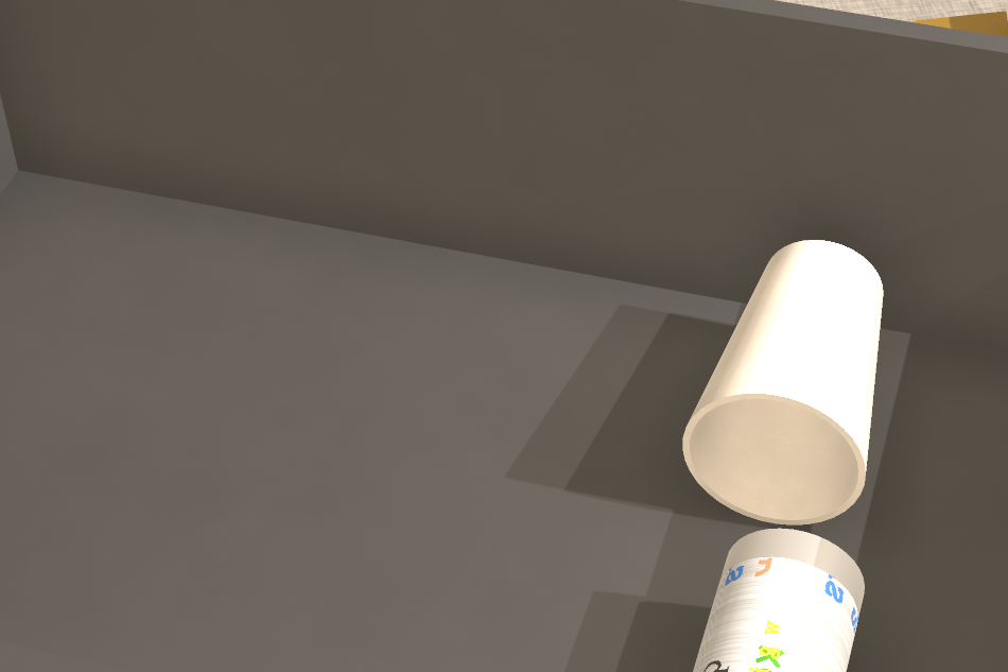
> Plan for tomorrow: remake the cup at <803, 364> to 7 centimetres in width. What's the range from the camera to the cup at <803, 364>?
89.5 centimetres.
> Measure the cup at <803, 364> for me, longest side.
12.3 centimetres.
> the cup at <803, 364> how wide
6.7 centimetres.
